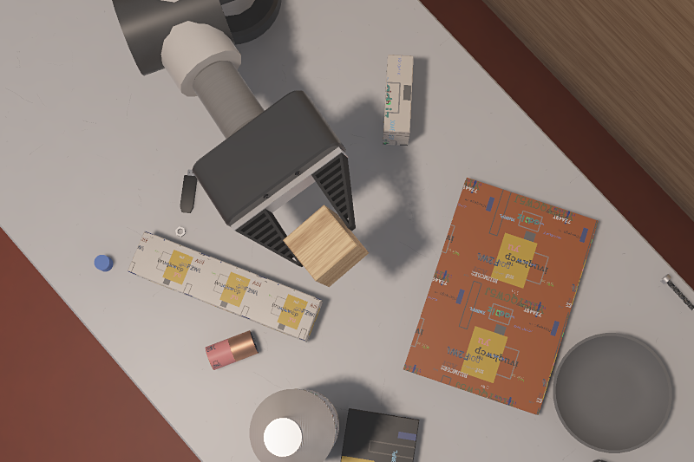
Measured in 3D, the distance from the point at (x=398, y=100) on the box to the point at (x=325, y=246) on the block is 27.3cm.
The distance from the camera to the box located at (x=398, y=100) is 119.4cm.
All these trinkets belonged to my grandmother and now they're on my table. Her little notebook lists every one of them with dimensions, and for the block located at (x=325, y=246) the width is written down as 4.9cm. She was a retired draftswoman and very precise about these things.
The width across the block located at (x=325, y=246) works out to 4.9cm.
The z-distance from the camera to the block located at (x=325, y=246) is 98.2cm.
